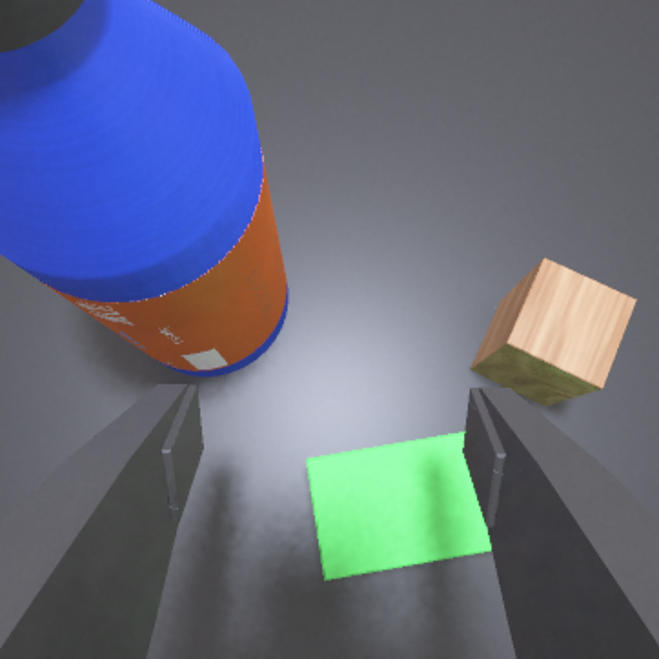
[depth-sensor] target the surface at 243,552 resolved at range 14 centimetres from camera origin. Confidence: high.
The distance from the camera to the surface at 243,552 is 14 centimetres.
